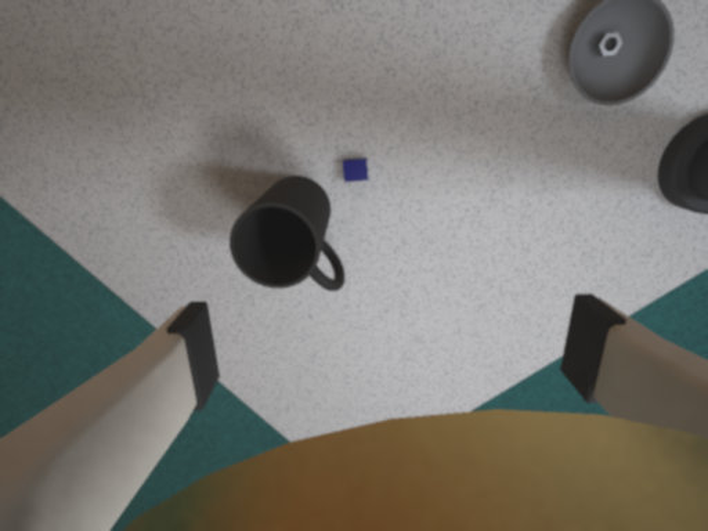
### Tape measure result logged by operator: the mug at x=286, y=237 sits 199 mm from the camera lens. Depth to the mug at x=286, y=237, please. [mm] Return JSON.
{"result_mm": 199}

